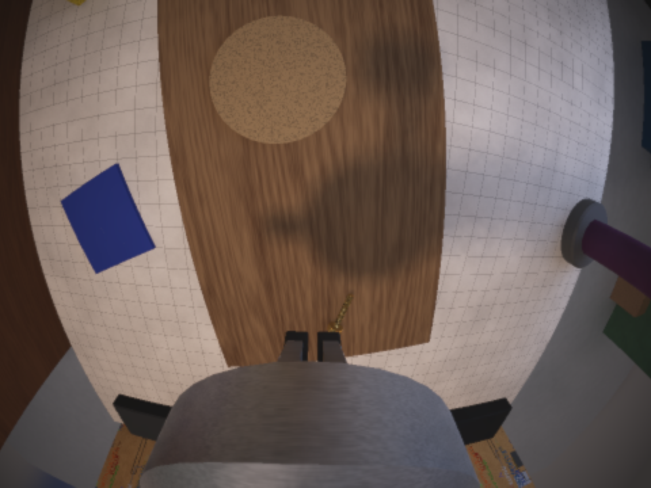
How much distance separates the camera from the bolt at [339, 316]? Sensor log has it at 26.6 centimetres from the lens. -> 26.6 centimetres.
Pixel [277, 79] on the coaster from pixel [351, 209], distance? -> About 12 centimetres.
